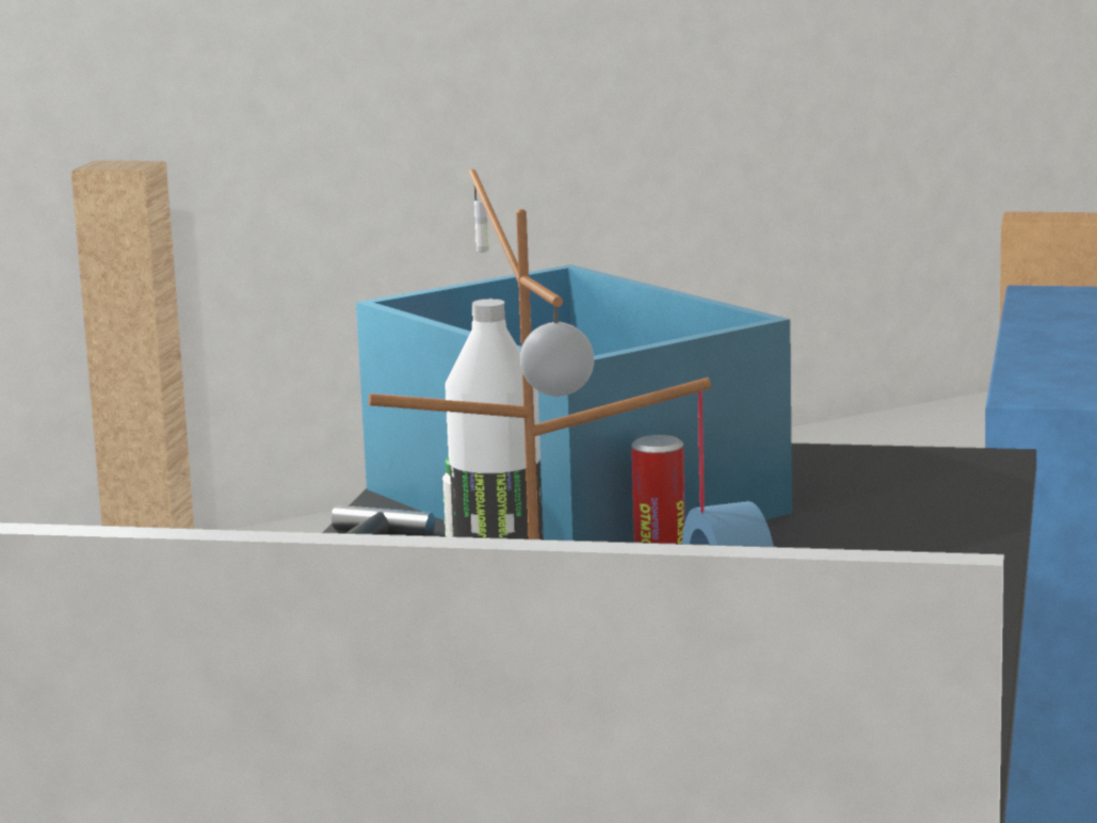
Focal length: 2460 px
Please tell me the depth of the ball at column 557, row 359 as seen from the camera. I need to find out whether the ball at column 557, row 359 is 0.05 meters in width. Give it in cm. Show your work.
Actual size ≈ 5.5 cm
Endpoints: (520, 359), (593, 359)
Size in the image = 593 − 520 = 73 px
Distance from the camera = focal length × actual size ÷ size in the image = 2460 × 5.5 ÷ 73 = 185.3 cm
